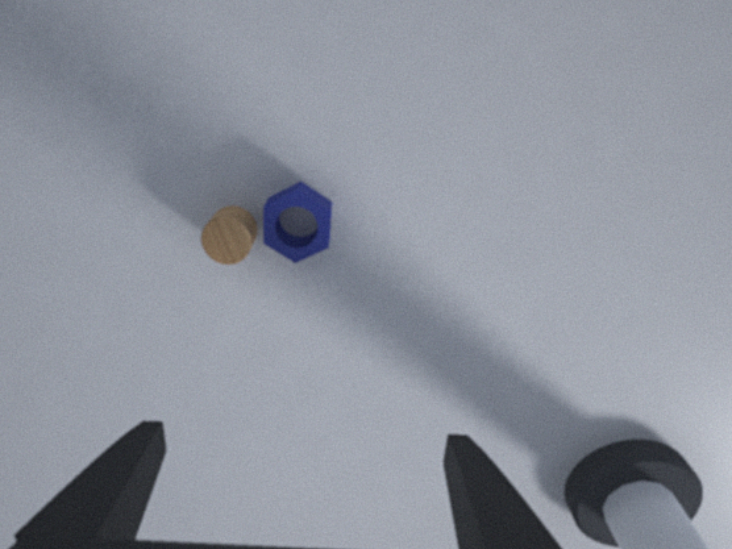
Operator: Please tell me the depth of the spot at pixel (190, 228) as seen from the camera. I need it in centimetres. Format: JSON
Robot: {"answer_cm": 33.4}
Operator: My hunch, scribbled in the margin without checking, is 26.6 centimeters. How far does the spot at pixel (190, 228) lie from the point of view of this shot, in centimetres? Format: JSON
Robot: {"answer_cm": 33.4}
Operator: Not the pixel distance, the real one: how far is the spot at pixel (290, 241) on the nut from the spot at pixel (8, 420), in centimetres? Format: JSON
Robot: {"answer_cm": 26.7}
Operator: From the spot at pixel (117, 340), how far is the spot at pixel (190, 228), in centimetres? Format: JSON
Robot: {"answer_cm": 10.1}
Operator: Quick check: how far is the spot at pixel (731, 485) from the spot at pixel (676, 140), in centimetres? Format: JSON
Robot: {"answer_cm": 26.9}
